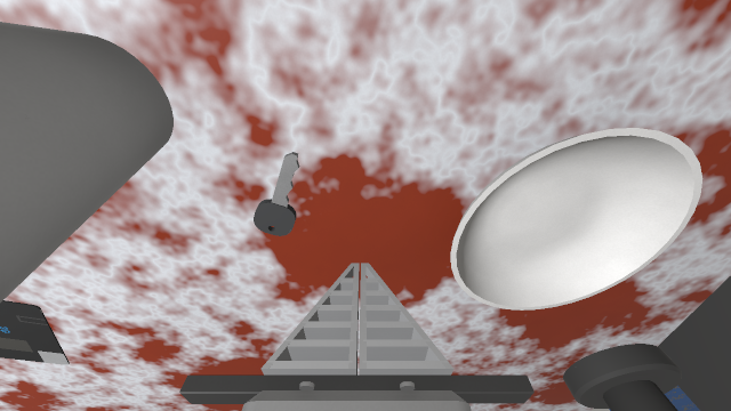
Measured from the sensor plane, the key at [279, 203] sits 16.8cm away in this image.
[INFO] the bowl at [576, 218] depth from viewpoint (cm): 18.1
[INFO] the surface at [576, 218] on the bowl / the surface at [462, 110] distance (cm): 11.7
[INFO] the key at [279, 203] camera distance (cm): 16.8
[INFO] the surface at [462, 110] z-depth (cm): 14.3
